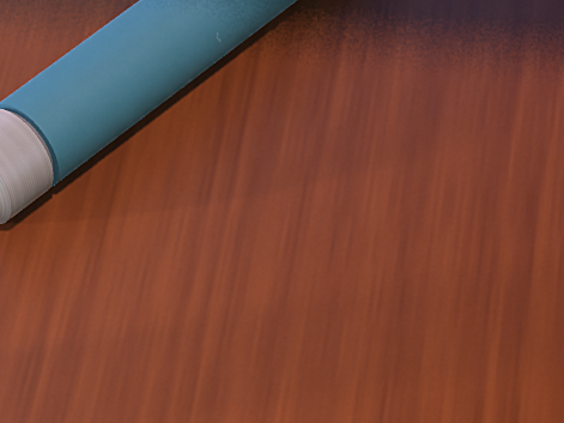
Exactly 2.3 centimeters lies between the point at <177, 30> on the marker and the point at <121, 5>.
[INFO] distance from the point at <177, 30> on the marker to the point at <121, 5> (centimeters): 2.3
